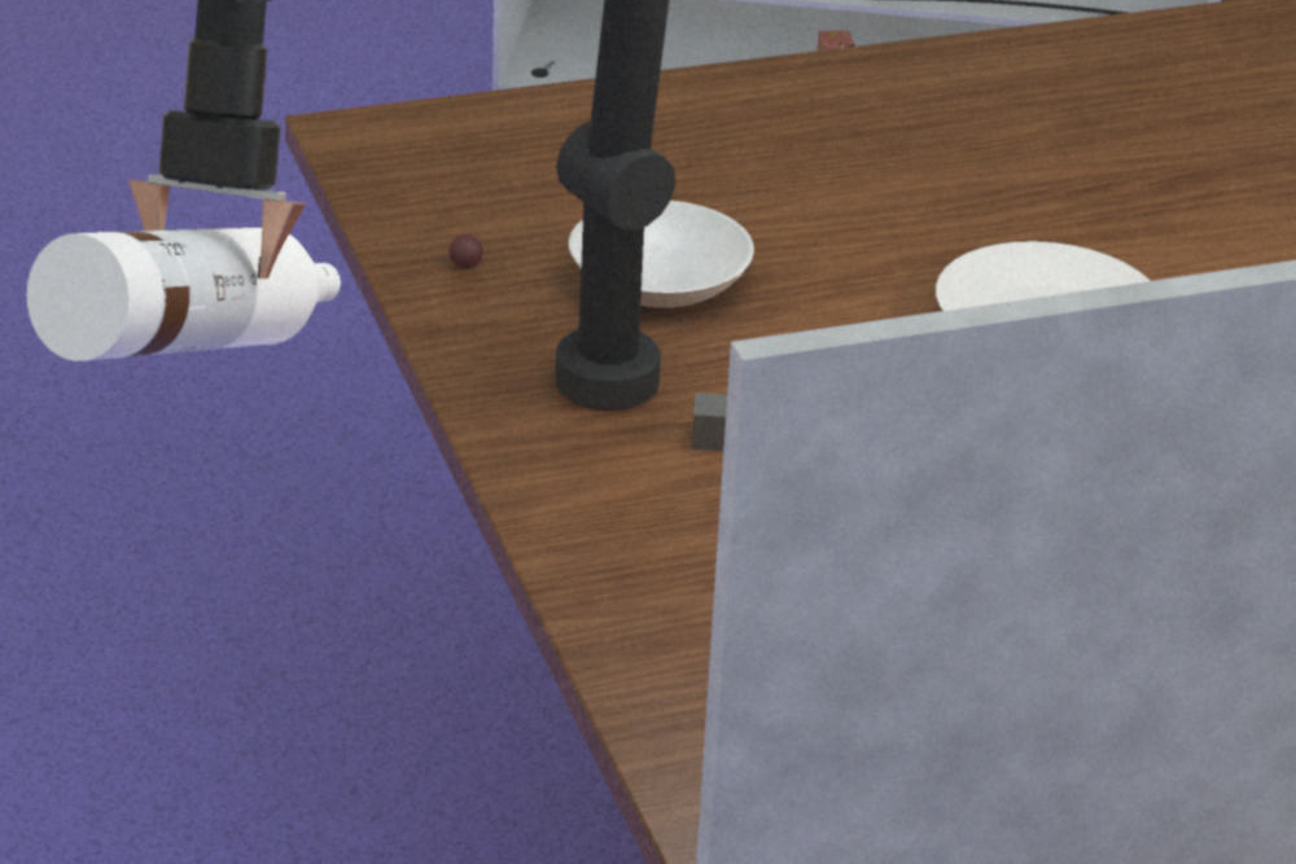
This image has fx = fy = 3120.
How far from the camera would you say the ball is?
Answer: ~2.71 m
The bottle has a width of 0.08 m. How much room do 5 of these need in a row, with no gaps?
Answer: 0.4 m
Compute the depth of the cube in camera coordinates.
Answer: ~2.33 m
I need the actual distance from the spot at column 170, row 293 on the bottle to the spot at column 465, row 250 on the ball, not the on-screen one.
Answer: ~0.54 m
